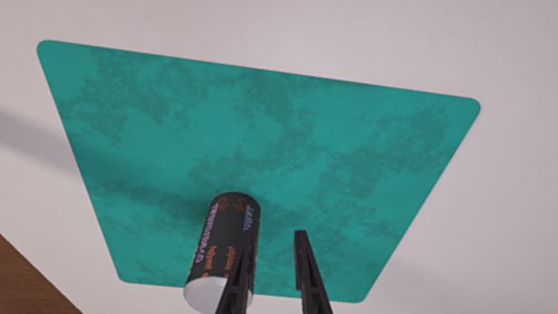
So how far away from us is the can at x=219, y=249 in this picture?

~26 centimeters

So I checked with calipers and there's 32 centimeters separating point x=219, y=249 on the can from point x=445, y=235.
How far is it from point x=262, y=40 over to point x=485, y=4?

~18.6 centimeters

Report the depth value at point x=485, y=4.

~22.2 centimeters

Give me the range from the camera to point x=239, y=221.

~29.7 centimeters

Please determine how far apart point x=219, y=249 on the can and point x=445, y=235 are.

32 centimeters

